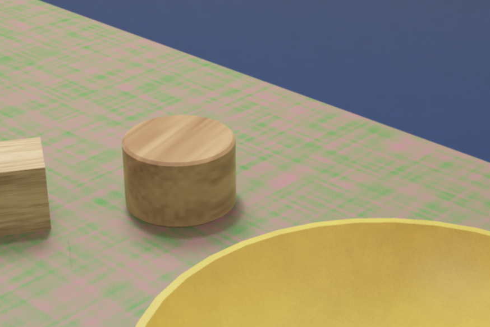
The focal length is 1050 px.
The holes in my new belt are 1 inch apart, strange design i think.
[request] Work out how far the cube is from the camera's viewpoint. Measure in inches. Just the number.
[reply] 18
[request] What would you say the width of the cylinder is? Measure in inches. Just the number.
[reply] 2
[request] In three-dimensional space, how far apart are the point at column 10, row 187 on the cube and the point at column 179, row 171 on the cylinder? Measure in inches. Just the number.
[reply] 3
